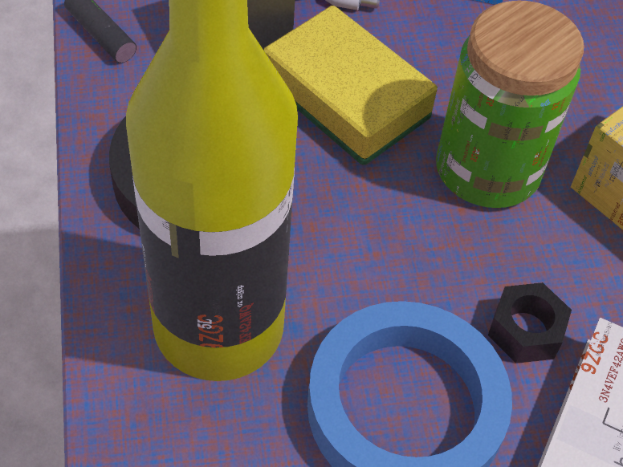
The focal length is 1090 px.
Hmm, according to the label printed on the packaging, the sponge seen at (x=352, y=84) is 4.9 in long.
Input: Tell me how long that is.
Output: 4.9 in
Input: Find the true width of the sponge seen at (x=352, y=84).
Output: 3.3 in
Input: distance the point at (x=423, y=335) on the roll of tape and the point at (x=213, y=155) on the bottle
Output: 10.2 in
